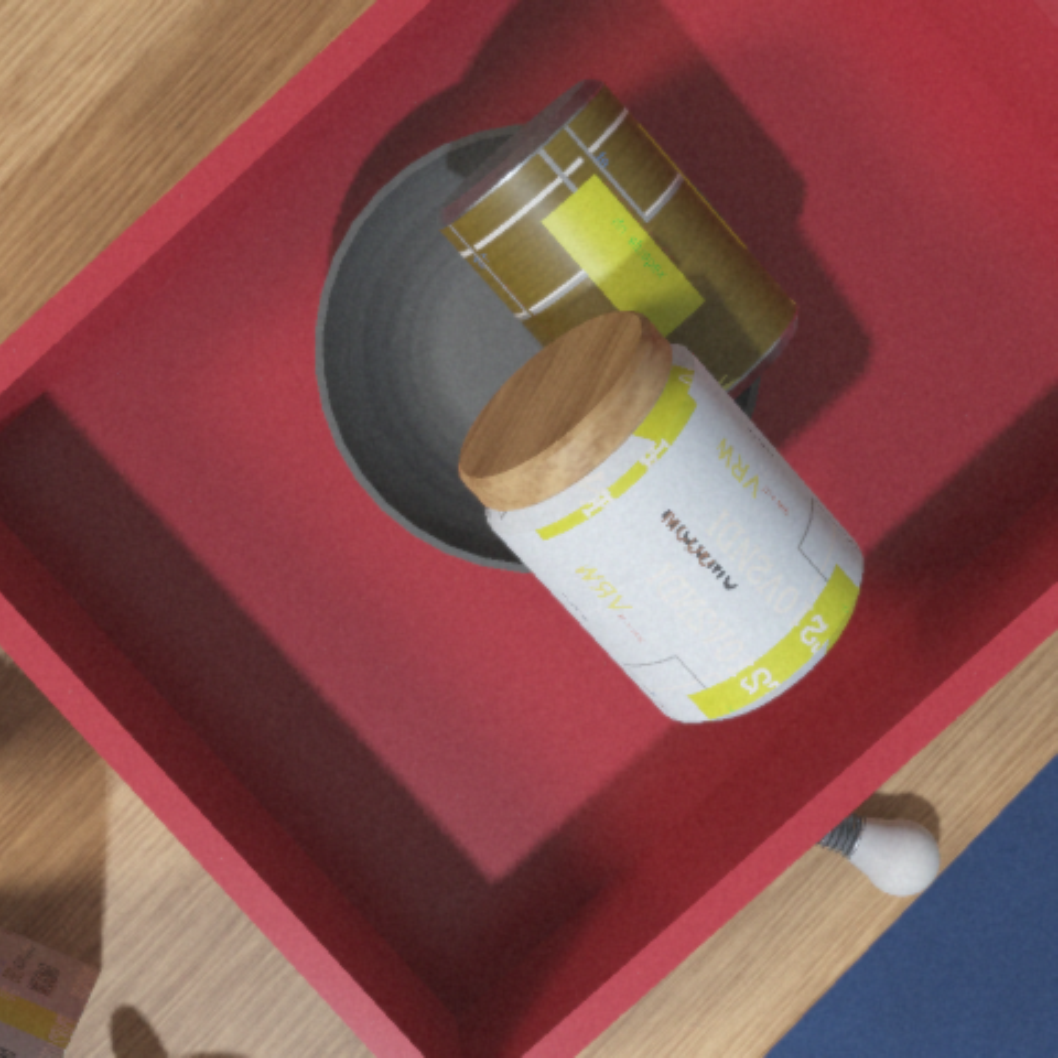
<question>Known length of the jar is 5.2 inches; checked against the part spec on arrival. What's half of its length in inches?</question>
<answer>2.6 inches</answer>
